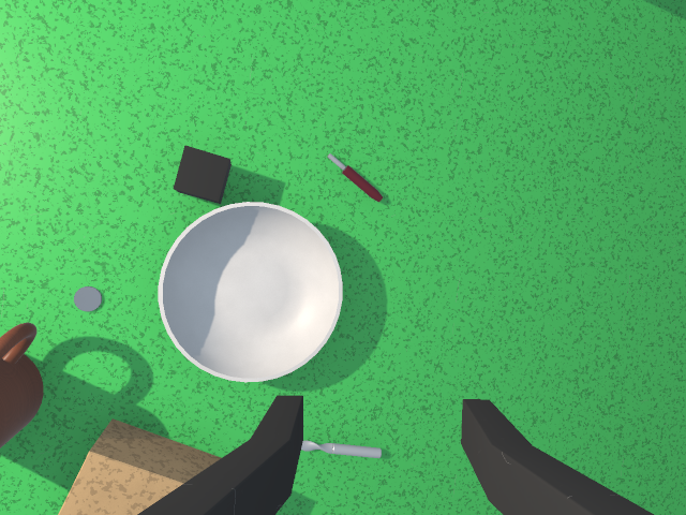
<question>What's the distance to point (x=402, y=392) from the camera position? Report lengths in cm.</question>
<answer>41.4 cm.</answer>
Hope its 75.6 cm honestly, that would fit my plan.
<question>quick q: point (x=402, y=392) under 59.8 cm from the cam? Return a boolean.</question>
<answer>True</answer>
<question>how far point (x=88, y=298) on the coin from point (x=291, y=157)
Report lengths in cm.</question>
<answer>19.3 cm.</answer>
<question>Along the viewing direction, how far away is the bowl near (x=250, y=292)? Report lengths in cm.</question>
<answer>37.8 cm.</answer>
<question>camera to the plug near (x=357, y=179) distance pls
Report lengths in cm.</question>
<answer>38.7 cm.</answer>
